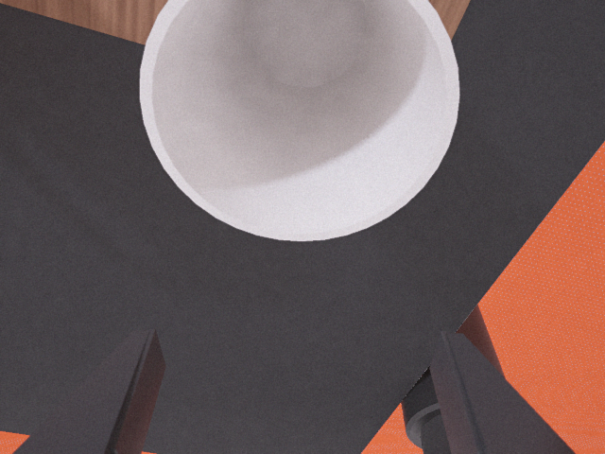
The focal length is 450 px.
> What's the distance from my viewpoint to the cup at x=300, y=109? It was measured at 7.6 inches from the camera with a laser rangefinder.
The z-distance from the camera to the cup at x=300, y=109 is 7.6 inches.
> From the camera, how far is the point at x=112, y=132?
The distance from the camera to the point at x=112, y=132 is 9 inches.
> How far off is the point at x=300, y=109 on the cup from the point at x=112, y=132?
The direct distance between the point at x=300, y=109 on the cup and the point at x=112, y=132 works out to 4 inches.
